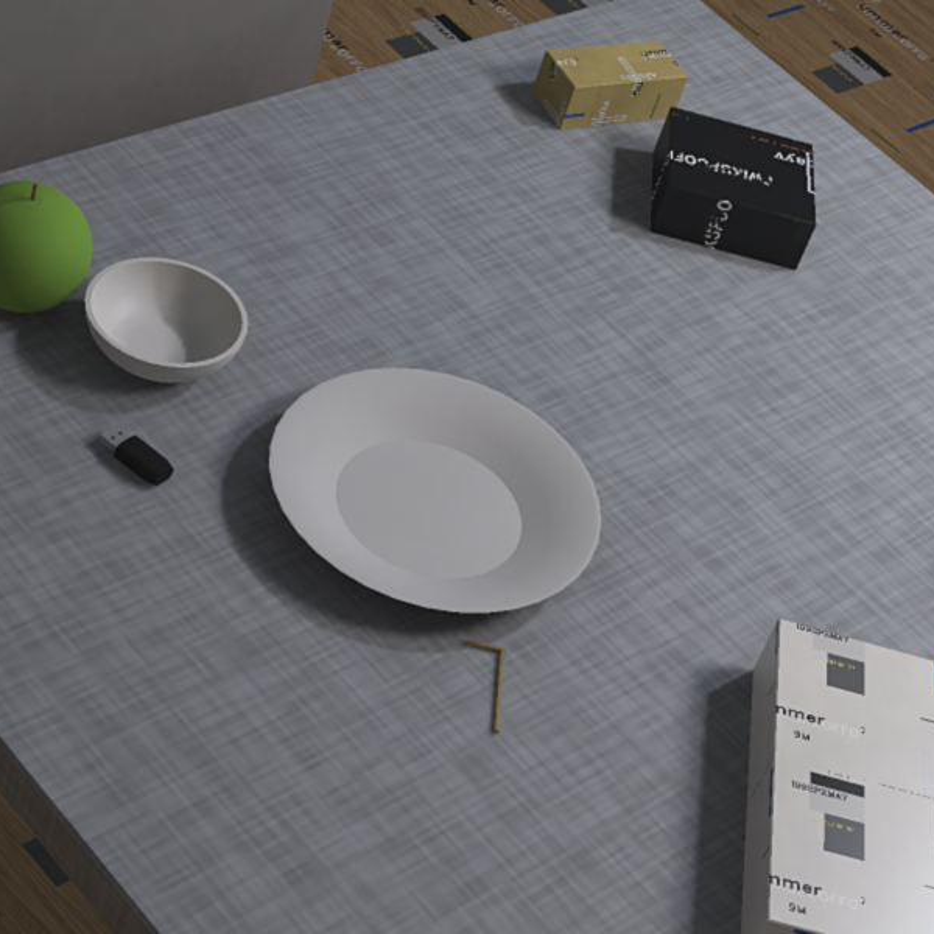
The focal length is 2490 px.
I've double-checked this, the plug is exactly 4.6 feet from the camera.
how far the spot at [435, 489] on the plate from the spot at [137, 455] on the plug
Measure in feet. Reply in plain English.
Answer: The distance from the spot at [435, 489] on the plate to the spot at [137, 455] on the plug is 0.6 feet.
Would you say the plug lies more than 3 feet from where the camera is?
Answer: Yes
